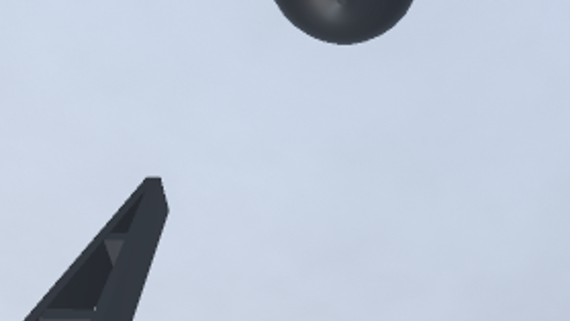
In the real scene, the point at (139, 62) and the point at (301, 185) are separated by 76 mm, point to point.
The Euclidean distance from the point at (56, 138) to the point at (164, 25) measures 67 mm.
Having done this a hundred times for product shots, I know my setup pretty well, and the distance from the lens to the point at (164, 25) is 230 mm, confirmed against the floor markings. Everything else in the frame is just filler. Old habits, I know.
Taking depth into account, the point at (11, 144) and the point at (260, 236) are 102 mm apart.
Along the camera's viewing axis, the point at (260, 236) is 290 mm out.
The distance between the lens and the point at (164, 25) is 230 mm.
